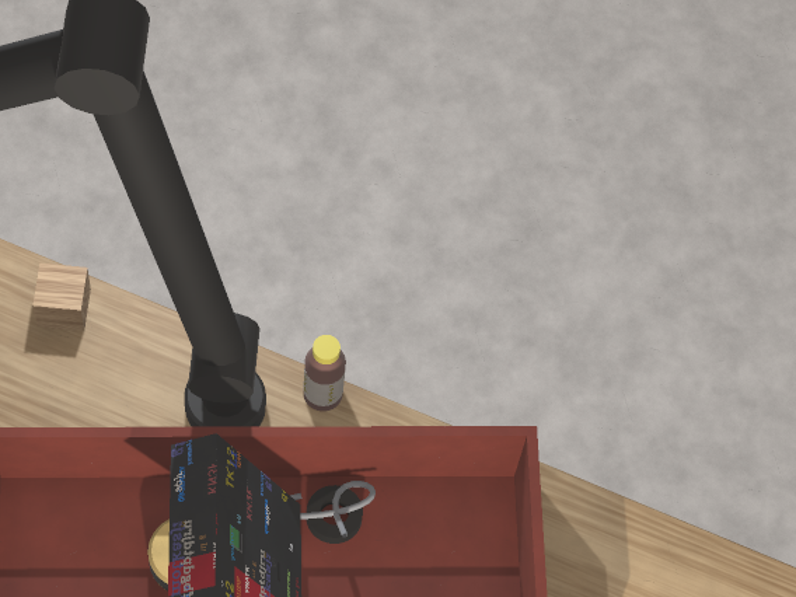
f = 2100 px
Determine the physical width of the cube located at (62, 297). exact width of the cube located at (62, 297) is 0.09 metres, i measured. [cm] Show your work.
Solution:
Real span = 9.0 cm (as stated)
So the width is 9.0 cm.
